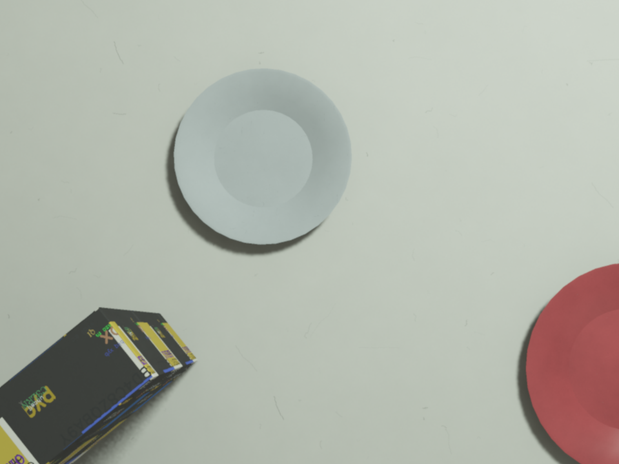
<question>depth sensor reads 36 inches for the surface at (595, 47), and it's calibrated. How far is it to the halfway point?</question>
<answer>That would be 18 inches.</answer>
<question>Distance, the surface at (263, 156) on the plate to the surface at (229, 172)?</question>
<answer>I get 1.3 inches.</answer>
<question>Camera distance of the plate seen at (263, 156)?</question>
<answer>Depth: 35.2 inches.</answer>
